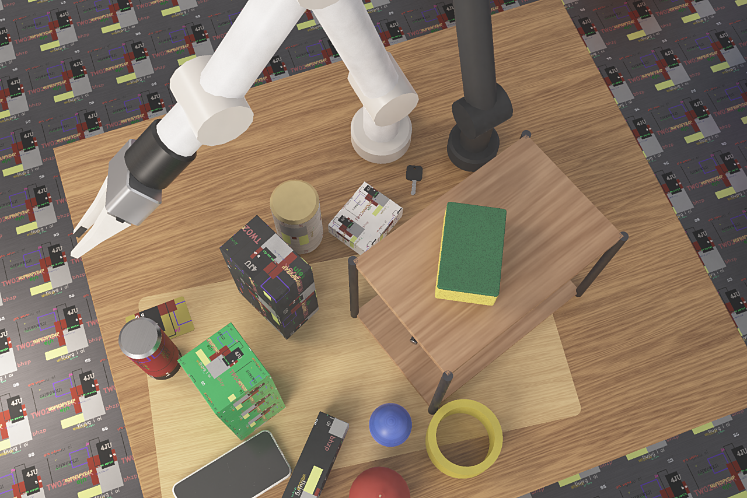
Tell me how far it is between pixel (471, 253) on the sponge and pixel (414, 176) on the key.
Approximately 0.344 m.

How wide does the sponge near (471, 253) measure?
Looks like 0.07 m.

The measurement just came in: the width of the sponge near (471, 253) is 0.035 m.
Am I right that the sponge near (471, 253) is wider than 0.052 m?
No

